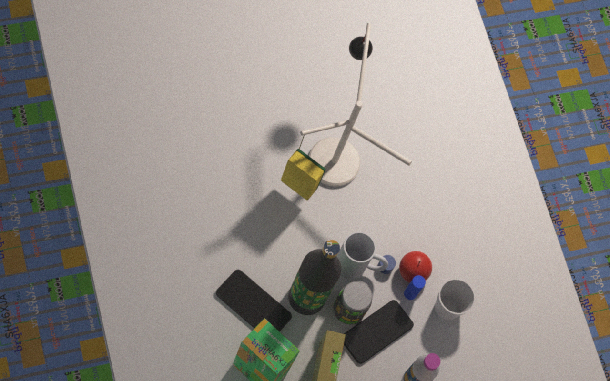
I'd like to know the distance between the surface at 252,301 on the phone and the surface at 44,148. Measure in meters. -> They're about 1.2 m apart.
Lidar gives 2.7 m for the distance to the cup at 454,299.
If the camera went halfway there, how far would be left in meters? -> Going by the figure you gave, it's 1.35 m.
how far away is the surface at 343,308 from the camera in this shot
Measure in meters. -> It's 2.58 m away.
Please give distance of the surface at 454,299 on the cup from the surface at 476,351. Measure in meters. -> 0.12 m
